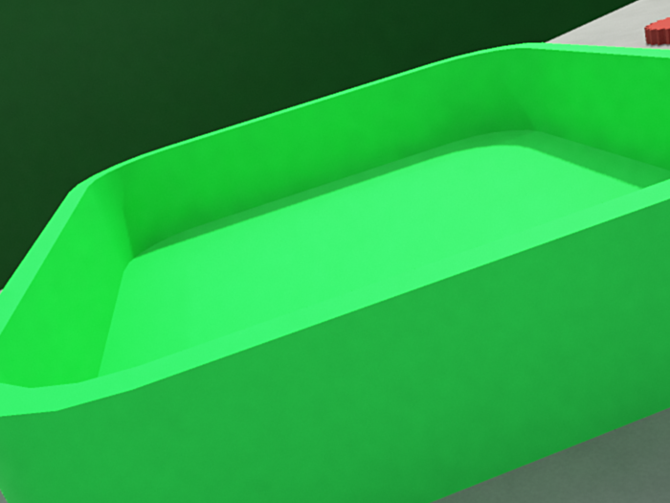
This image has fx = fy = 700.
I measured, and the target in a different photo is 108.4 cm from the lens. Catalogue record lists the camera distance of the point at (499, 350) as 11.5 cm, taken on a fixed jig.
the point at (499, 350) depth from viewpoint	11.5 cm.
